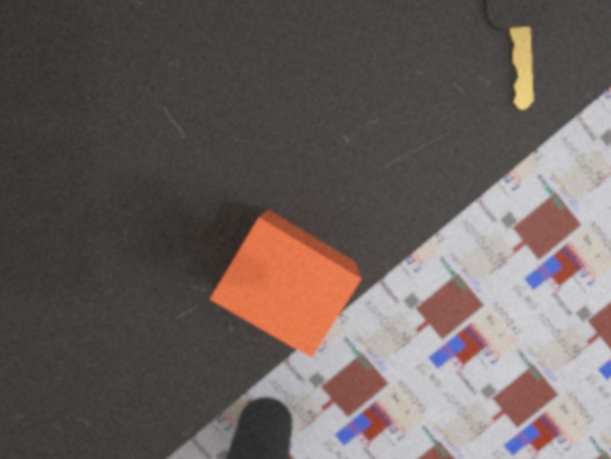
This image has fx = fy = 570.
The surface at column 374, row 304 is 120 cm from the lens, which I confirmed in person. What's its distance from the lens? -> Depth: 120 cm.
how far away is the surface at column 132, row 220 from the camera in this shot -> The depth is 32.1 cm.
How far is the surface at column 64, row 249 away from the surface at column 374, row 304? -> It comes to 93.1 cm.
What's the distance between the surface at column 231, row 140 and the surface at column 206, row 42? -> It comes to 5.3 cm.
